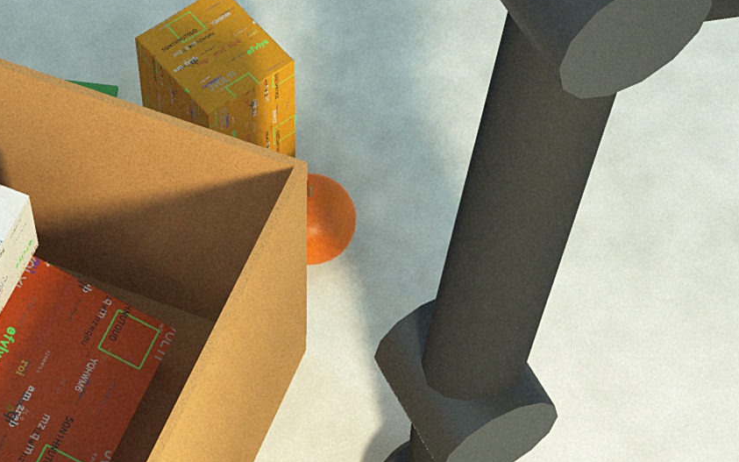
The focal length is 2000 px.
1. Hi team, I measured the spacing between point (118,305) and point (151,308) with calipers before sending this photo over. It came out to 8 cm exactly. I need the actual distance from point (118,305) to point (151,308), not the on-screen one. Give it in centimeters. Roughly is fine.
From what you told me, 8 cm.
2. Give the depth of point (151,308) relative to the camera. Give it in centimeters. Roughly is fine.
The camera is 143 cm from point (151,308).
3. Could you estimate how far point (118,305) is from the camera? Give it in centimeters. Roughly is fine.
The camera is 135 cm from point (118,305).
